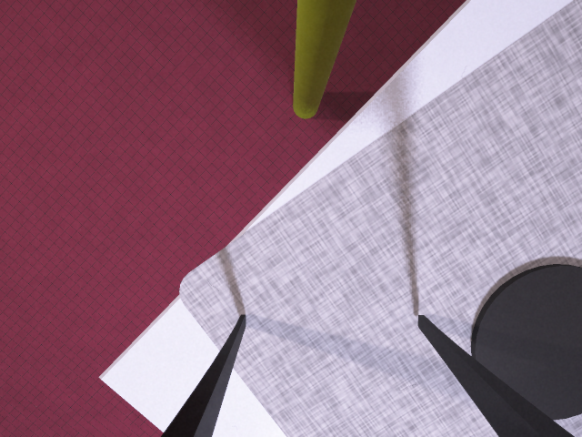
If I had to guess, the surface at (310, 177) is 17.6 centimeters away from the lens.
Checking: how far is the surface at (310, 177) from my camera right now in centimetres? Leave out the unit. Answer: 16.1
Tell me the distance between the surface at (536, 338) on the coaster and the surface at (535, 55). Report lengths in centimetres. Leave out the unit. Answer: 16.6
